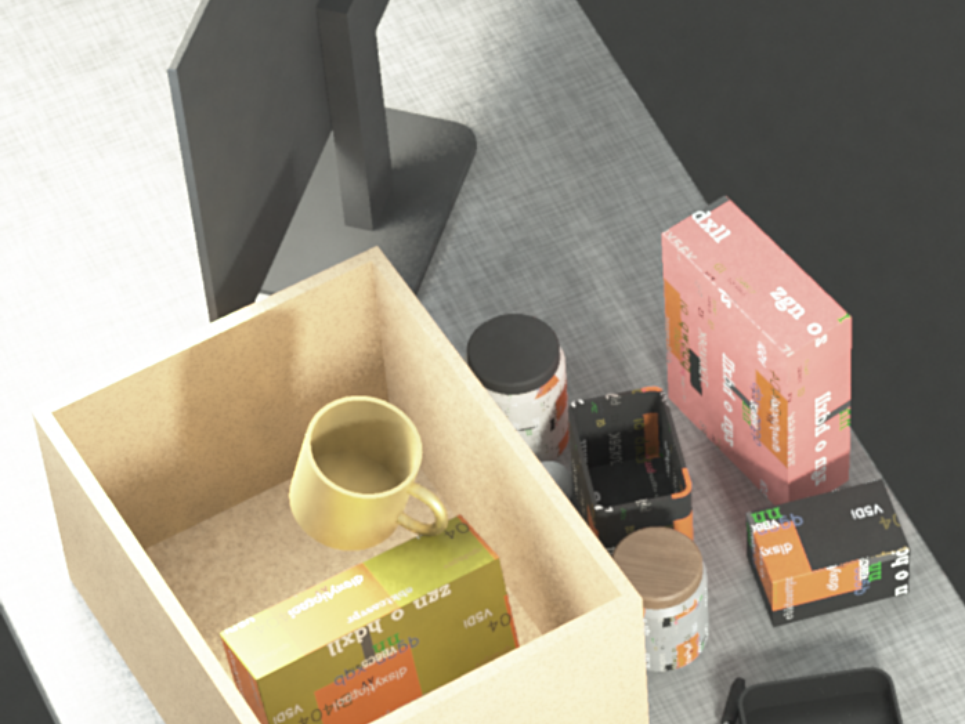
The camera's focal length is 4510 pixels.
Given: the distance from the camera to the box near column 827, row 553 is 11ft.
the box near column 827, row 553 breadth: 0.4ft
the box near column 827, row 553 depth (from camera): 11ft
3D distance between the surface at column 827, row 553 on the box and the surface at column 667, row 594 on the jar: 0.4ft
